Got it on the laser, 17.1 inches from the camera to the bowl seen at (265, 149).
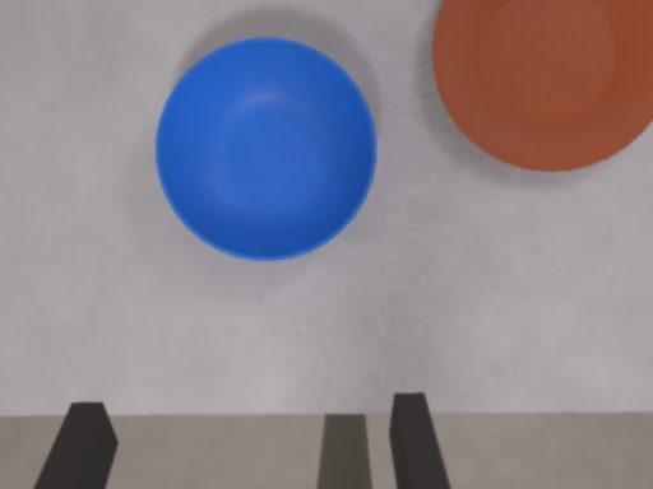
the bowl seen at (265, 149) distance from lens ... 17.1 inches.
